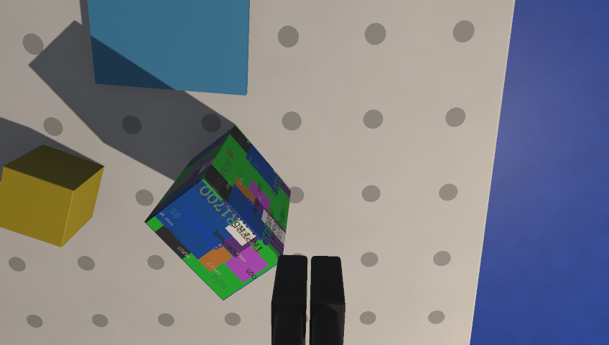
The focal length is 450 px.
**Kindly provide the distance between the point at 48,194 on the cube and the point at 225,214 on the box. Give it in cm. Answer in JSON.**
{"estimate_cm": 13.1}

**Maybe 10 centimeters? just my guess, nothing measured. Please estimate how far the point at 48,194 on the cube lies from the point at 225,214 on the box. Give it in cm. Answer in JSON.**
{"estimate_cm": 13.1}

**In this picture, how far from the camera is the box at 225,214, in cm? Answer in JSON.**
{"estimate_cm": 22.2}

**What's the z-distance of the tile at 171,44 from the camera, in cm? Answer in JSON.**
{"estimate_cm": 27.7}

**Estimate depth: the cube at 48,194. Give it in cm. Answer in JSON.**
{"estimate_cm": 27.7}

